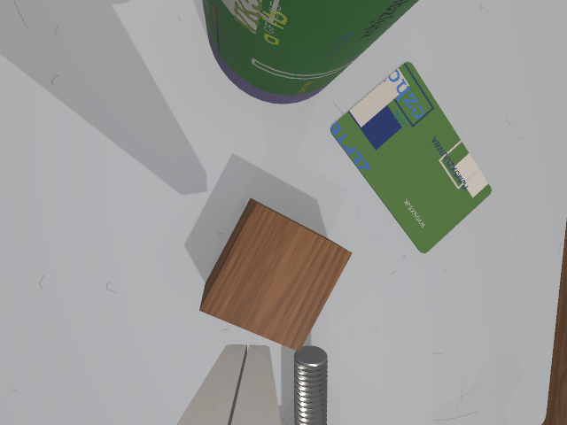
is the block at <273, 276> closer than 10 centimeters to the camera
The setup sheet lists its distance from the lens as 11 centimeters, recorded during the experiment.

No

